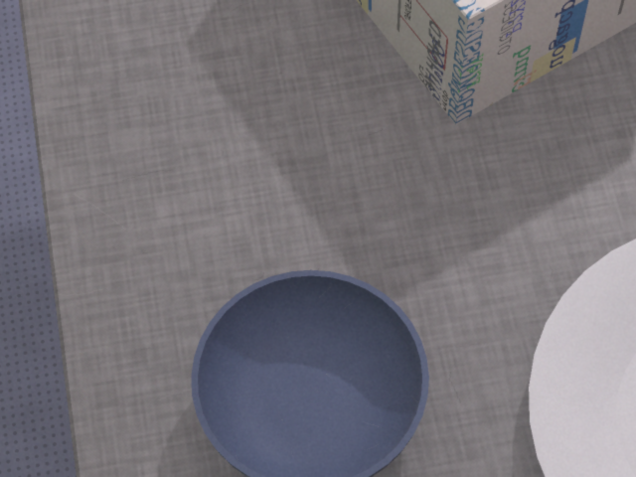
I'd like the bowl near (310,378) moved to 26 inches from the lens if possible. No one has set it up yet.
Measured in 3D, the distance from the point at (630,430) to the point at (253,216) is 8.3 inches.
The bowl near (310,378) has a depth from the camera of 29.8 inches.
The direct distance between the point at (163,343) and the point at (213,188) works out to 3.4 inches.
